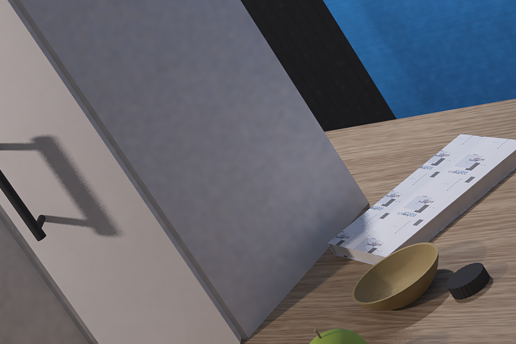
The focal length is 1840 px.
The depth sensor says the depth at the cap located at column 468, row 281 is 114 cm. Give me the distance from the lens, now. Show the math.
Distance = 114.0 cm, as given
So the depth is 114.0 cm.
